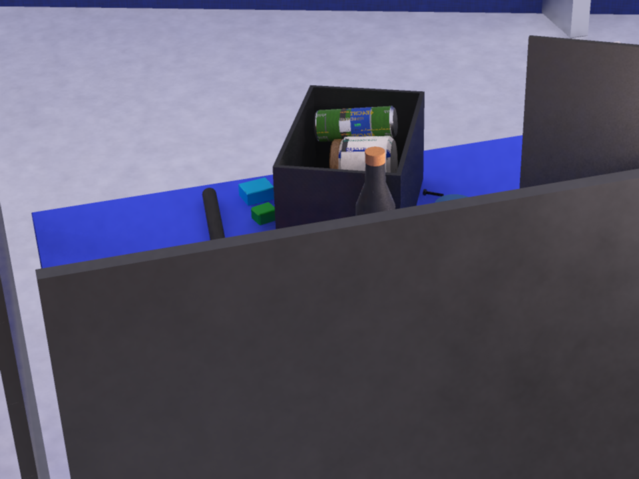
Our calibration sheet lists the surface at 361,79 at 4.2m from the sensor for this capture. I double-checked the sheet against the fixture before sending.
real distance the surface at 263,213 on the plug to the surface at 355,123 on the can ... 0.2m
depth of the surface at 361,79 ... 4.2m
